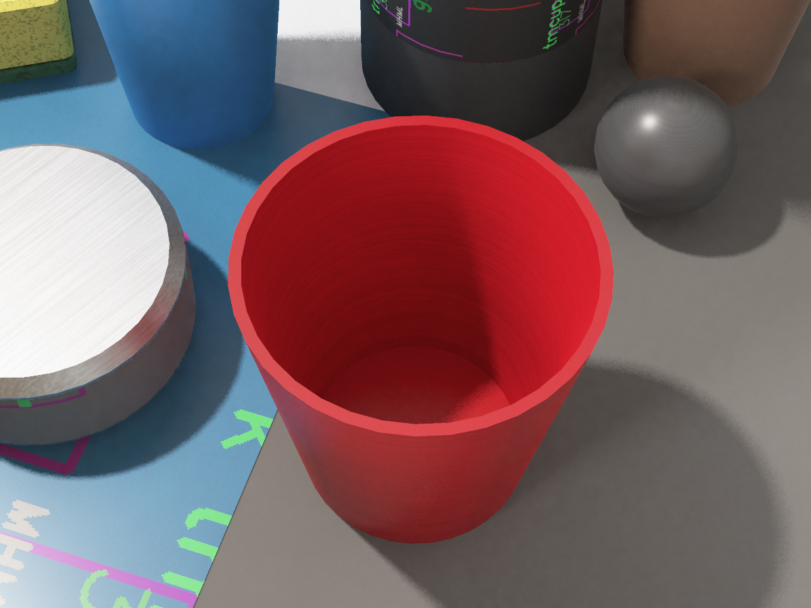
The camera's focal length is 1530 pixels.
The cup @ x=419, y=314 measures 87 millimetres across.
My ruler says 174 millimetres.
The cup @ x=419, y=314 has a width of 174 millimetres.
